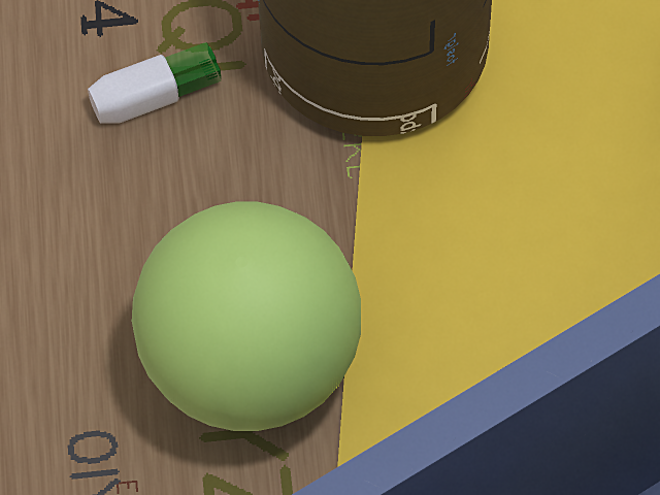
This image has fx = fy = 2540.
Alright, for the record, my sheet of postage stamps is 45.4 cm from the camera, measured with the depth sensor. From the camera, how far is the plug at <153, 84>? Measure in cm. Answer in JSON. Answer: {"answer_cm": 79.9}
